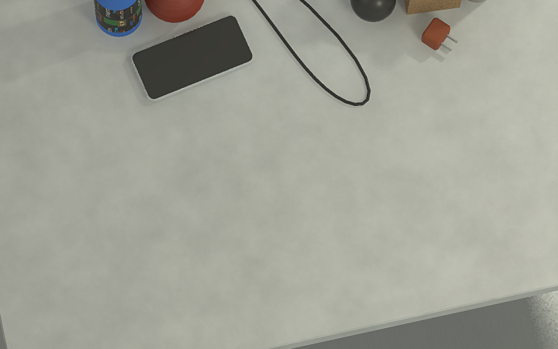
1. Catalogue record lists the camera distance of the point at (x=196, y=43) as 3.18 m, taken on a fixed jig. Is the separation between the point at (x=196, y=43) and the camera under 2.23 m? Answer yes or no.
No.
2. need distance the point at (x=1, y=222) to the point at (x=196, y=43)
Around 0.33 m.
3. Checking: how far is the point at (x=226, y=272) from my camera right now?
Around 3.1 m.
